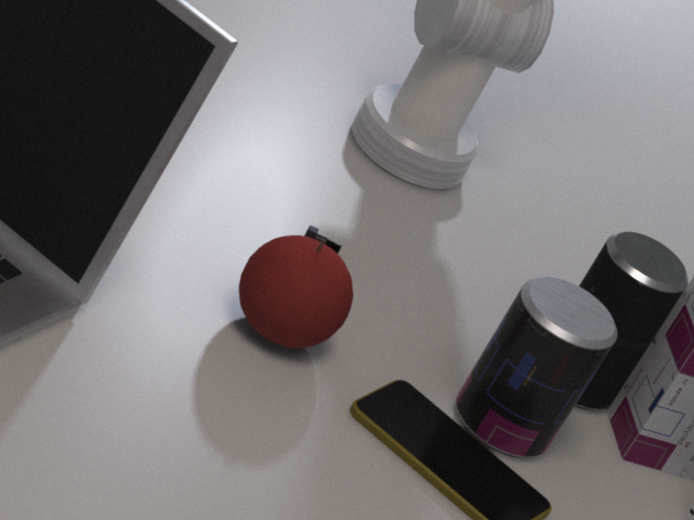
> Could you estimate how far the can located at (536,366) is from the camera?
approx. 1.84 m
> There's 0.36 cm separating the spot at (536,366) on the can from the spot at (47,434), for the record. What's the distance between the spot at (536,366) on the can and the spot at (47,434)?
That 0.36 cm doesn't fit this picture. I'd estimate 0.36 m.
